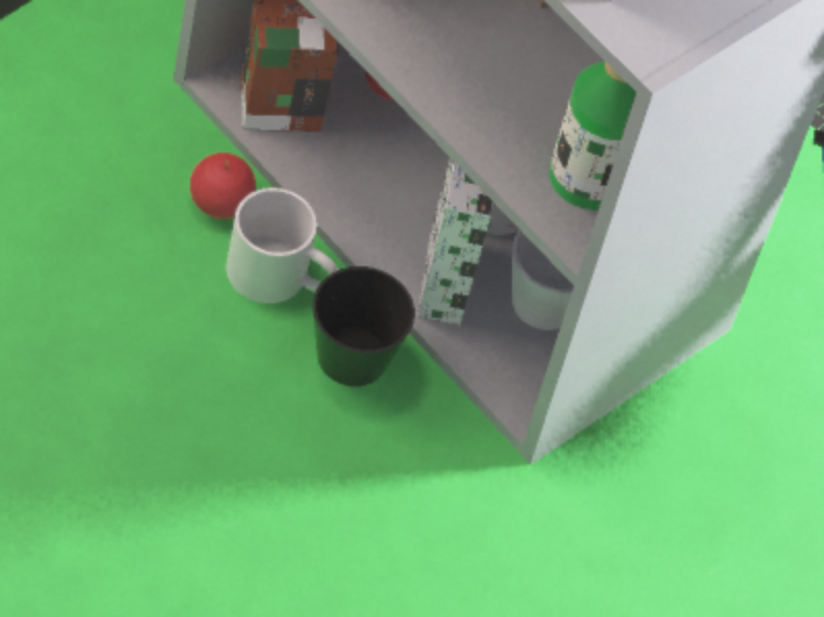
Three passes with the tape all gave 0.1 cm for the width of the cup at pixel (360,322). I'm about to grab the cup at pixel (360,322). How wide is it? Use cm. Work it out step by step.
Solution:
0.1 cm can't be right, so I'll go by the picture.
Distance from the camera ~ 311.4 cm
Edge pixels: (314, 326), (412, 326)
Apparent size = 412 - 314 = 98 px
Focal length ~ 3540 px
Actual size = distance from the camera * apparent size / focal length = 311.4 * 98 / 3540 = 8.6 cm
